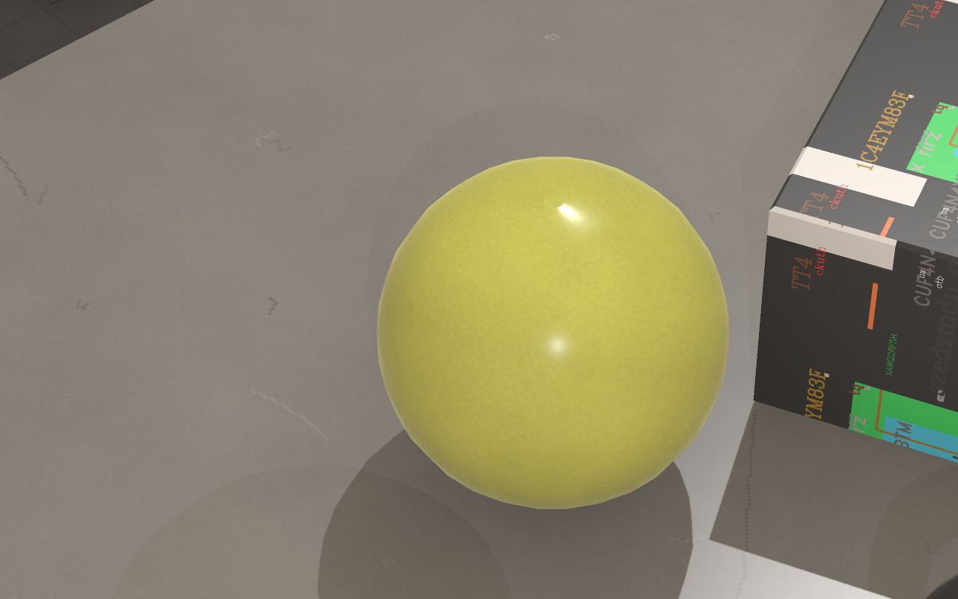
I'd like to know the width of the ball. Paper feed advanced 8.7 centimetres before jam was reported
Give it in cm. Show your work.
Depth ≈ 49.3 cm
Edges: (428, 456), (677, 207)
Size in the image = √((677 - 428)² + (456 - 207)²) = 352 px
Focal length ≈ 2660 px
Actual size = depth × size in the image / focal length = 49.3 × 352 / 2660 = 6.5 cm
